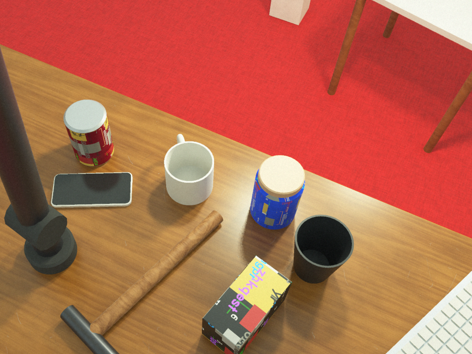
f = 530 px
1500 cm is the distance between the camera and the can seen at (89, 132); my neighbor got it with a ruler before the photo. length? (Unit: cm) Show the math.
1500 cm can't be right, so I'll go by the picture.
Depth: about 95.7 cm
Edges: (79, 100), (101, 164)
Size in pixels = sqrt((101 - 79)^2 + (164 - 100)^2) = 68 px
Physical size = depth * size in pixels / focal length = 95.7 * 68 / 530 = 12.3 cm
